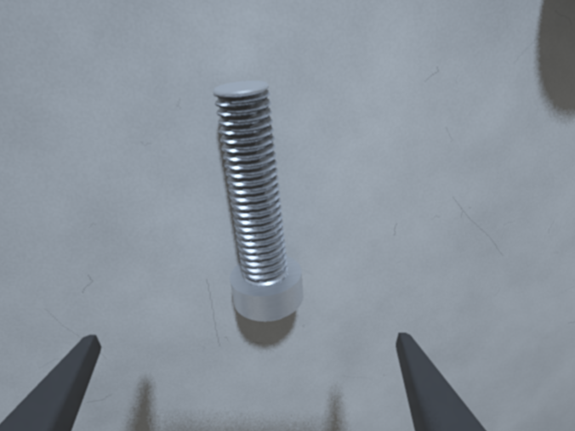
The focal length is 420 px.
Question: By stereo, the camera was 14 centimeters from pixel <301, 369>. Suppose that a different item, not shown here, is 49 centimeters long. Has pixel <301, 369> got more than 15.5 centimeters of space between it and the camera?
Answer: Nope

